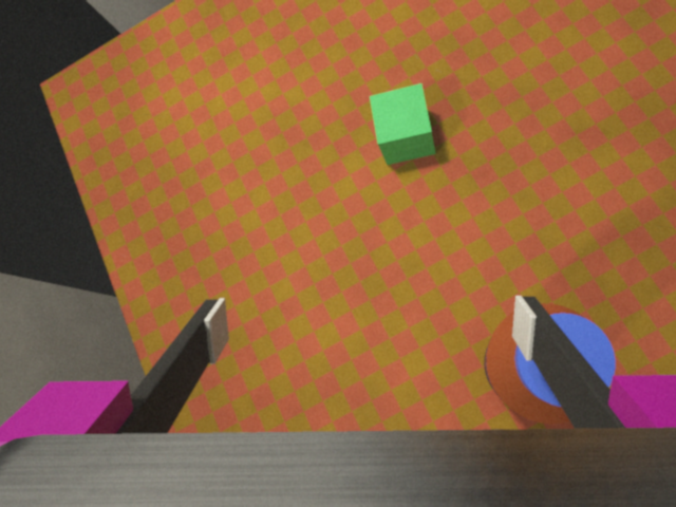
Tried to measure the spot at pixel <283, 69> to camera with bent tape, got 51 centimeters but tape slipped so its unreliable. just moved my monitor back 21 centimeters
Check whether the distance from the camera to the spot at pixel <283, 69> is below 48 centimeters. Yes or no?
Yes.

